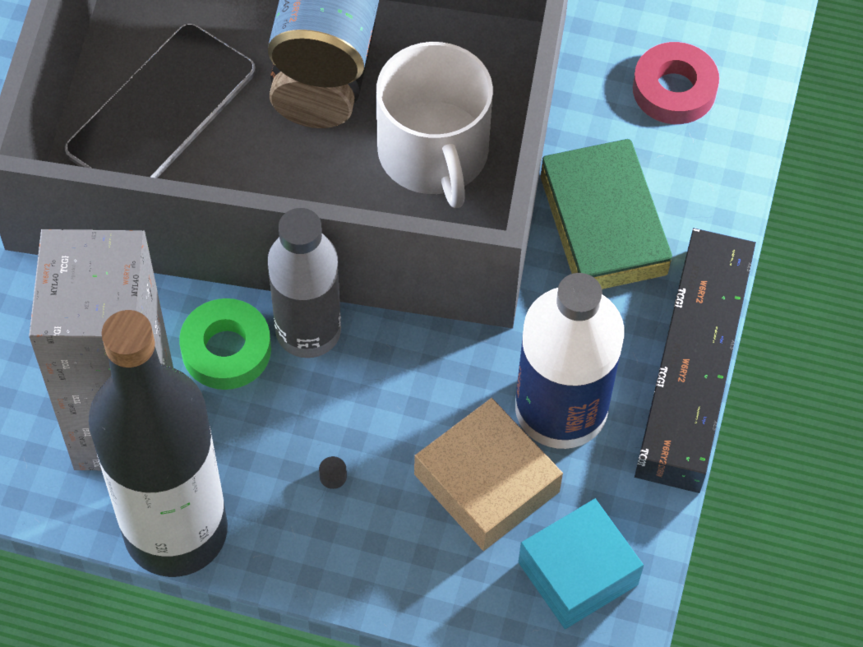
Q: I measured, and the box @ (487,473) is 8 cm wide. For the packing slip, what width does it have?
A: 8 cm
